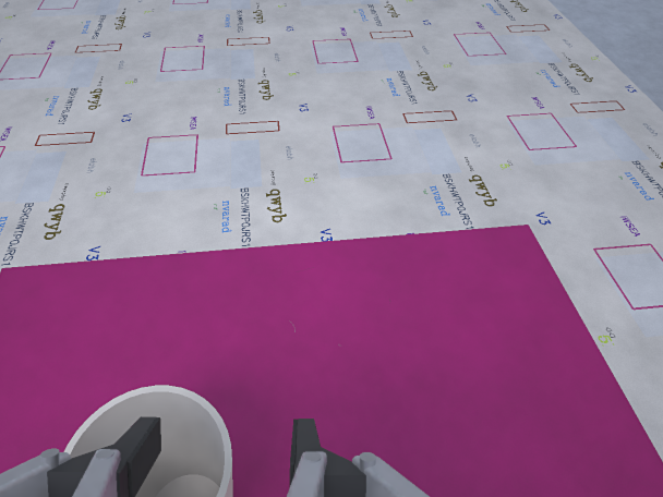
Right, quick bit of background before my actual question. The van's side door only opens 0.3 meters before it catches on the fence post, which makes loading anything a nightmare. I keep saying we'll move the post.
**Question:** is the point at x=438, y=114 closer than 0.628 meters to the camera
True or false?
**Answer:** True

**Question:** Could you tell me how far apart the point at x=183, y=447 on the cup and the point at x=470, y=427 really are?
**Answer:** 0.175 meters

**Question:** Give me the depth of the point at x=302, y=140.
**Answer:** 0.493 meters

